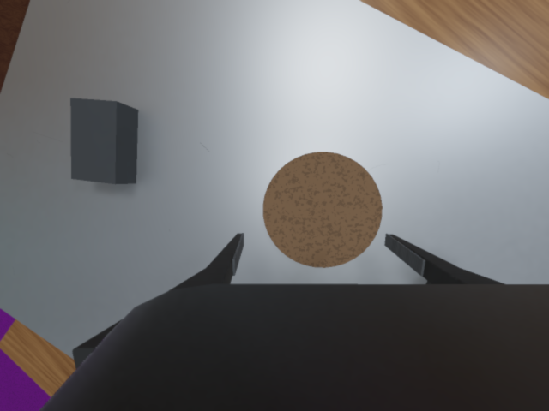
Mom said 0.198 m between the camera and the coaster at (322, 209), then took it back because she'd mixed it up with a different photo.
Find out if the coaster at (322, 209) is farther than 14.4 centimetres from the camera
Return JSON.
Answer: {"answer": true}
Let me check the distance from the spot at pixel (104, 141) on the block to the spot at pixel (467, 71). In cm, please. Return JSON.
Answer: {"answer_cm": 29.1}
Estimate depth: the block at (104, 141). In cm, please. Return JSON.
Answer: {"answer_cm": 20}
